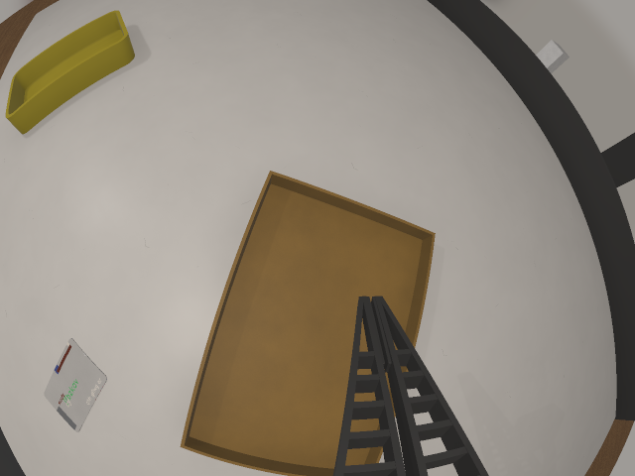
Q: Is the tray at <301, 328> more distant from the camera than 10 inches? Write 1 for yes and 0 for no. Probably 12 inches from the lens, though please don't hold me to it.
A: 0
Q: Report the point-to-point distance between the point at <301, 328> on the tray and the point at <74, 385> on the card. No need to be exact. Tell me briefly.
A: approx 9 inches
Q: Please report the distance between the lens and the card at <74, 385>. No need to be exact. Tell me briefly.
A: The depth is 6 inches.
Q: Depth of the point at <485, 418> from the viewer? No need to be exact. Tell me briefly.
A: It's 9 inches away.
